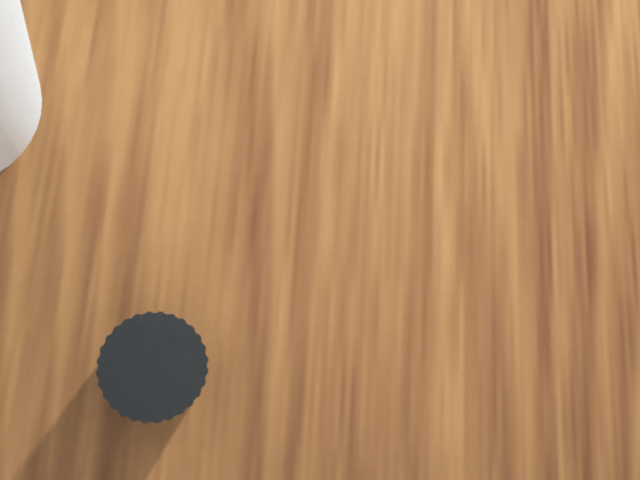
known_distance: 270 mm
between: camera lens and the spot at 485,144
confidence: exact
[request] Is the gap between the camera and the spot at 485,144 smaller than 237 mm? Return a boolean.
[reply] false
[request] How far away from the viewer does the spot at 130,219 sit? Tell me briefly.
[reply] 229 mm from the camera.
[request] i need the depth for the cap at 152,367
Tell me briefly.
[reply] The depth is 194 mm.
